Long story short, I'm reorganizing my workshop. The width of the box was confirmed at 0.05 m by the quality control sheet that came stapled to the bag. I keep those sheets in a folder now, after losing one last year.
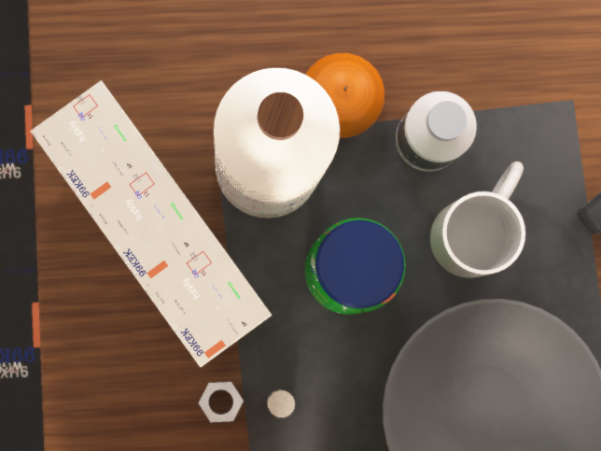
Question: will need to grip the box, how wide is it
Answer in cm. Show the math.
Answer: True span ~ 5.0 cm (your figure)
There's nothing to calculate: the width is 5.0 cm.
